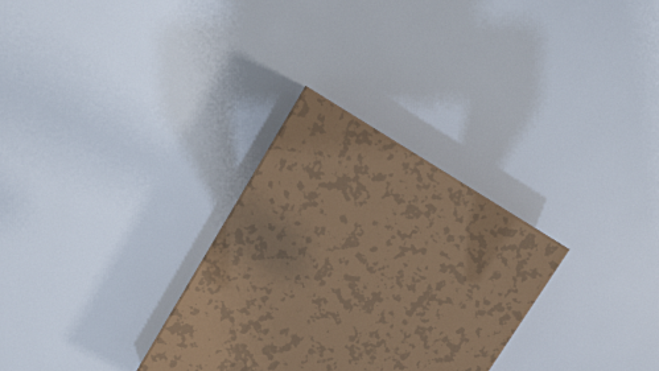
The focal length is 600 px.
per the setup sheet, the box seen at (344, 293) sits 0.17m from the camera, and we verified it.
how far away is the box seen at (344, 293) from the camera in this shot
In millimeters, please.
170 mm
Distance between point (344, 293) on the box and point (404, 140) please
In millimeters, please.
About 55 mm
